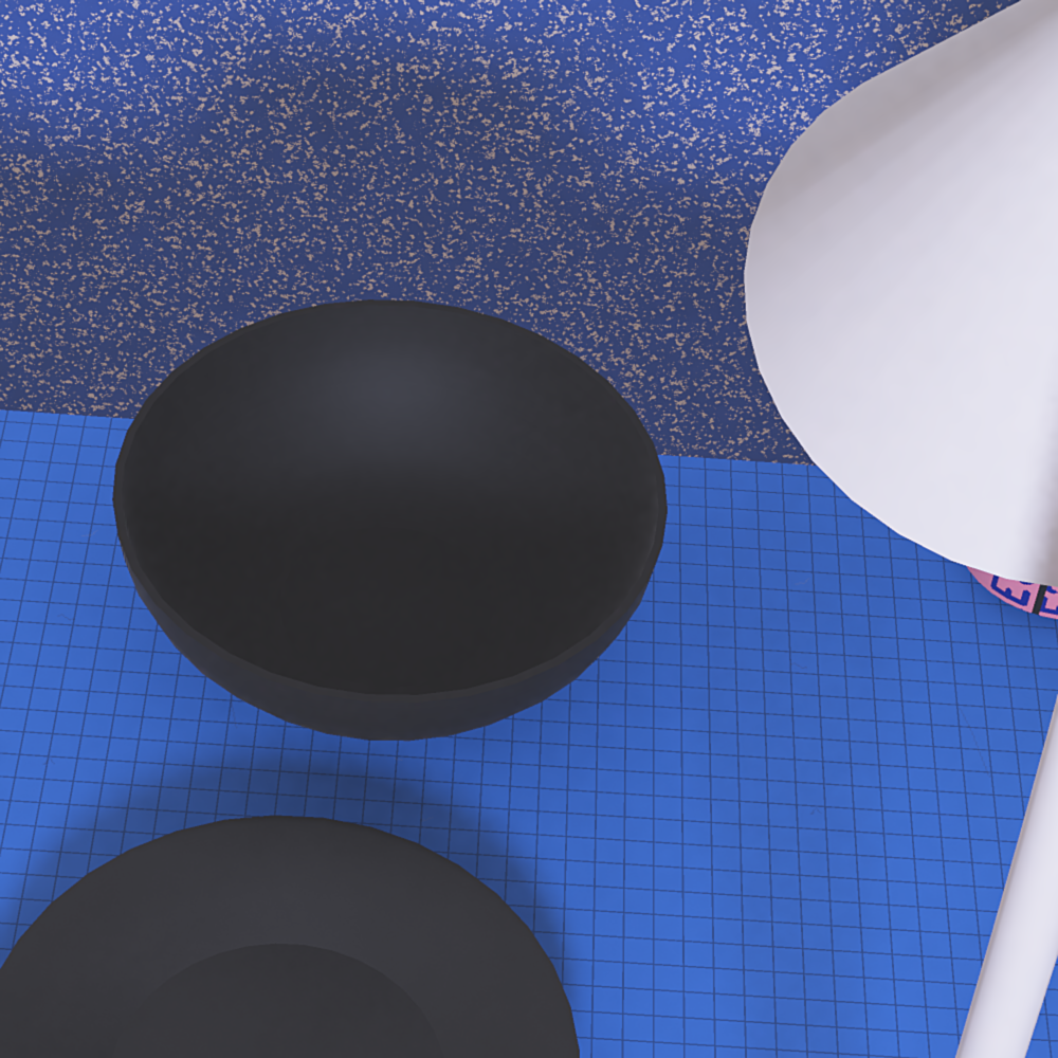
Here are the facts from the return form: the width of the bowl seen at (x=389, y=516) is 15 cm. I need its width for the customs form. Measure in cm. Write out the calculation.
Real span ≈ 15.0 cm (as stated)
Answer: 15.0 cm
